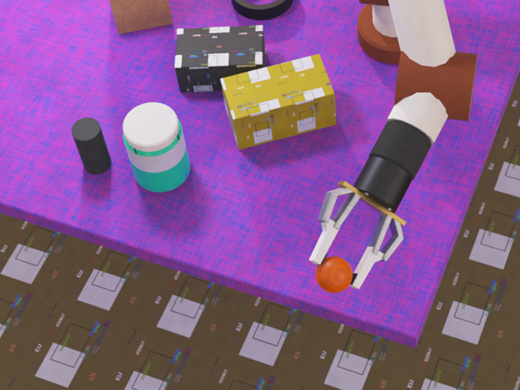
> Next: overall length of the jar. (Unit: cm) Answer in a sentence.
The span of the jar along its longest direction is 12cm.
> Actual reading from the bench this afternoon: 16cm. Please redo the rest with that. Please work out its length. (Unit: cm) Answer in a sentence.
The true length of the jar, not its pixel size, is 16cm.
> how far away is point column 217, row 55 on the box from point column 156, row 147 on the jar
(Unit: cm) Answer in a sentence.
The Euclidean distance from point column 156, row 147 on the jar to point column 217, row 55 on the box measures 27cm.
